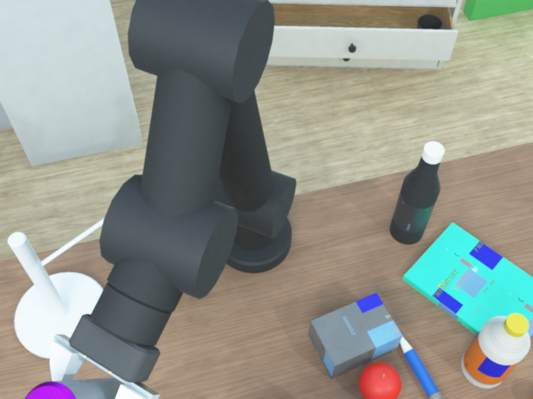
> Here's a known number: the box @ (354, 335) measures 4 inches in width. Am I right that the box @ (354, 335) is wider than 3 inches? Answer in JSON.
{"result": true}
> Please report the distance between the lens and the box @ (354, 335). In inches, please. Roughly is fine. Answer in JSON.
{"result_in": 31}
